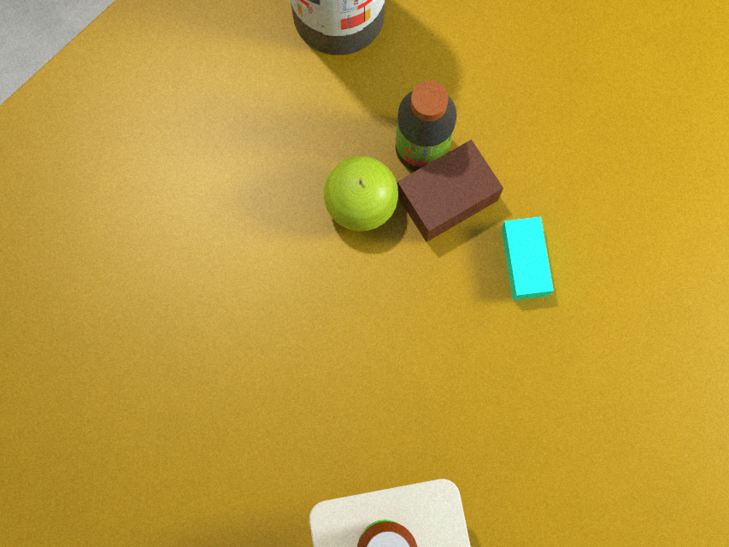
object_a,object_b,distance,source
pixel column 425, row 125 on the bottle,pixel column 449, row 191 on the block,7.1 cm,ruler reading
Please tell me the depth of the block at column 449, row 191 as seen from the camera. Approximately 84.9 cm.
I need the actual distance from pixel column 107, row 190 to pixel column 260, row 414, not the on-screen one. Approximately 24.4 cm.
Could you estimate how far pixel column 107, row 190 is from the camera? Approximately 88.8 cm.
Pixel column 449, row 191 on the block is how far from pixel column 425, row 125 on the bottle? 7.1 cm.
